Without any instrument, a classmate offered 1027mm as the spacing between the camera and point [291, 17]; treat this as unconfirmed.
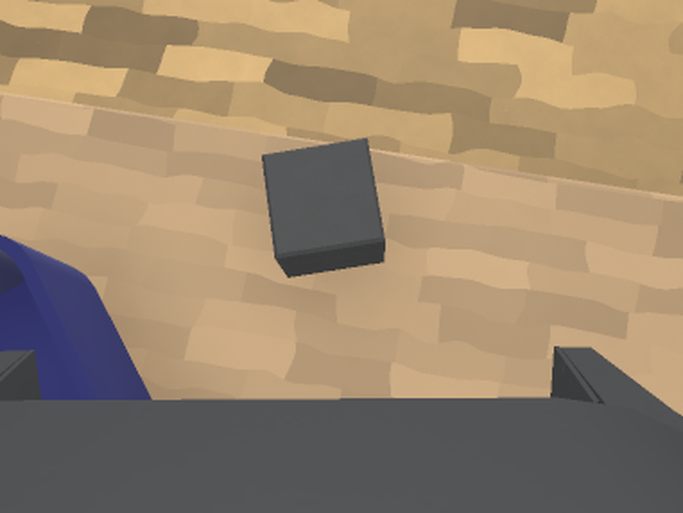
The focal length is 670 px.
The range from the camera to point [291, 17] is 1039mm.
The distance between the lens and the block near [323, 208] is 271mm.
